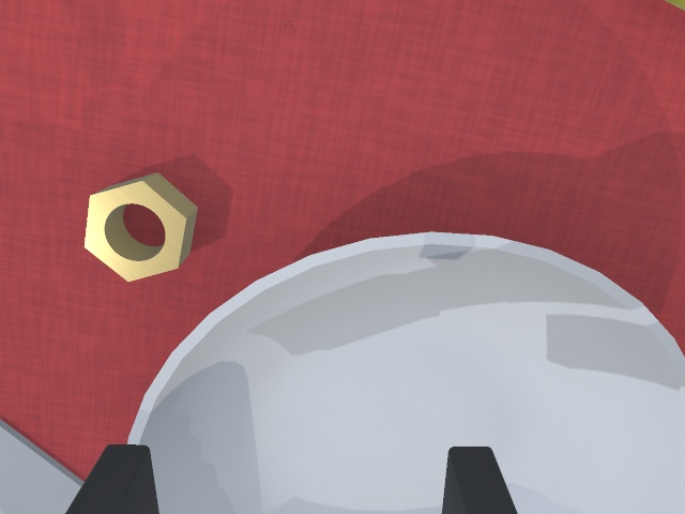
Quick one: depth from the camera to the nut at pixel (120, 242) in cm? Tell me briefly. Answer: Estimated at 14.6 centimeters.
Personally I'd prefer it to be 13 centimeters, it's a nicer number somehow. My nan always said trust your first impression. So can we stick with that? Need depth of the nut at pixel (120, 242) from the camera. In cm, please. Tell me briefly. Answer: Around 14.6 centimeters.
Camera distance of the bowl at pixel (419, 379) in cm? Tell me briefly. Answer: It's roughly 16.8 centimeters from the lens.
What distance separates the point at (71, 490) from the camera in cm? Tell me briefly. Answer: It's 18 centimeters away.
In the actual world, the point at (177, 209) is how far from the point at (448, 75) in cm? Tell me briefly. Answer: Just about 8.3 centimeters.
